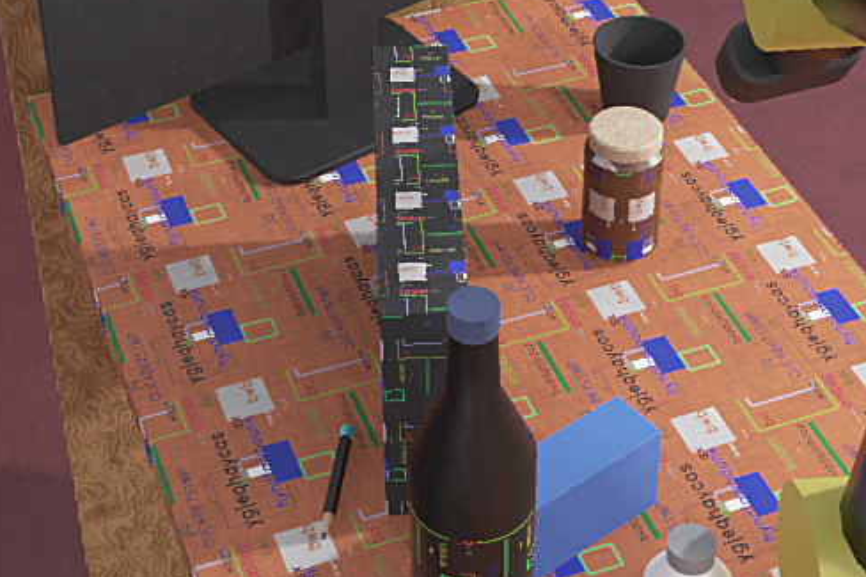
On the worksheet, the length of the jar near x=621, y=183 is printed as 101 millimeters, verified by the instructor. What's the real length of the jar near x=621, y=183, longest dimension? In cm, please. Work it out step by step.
Physical size = 10.1 cm (as stated)
So the length is 10.1 cm.
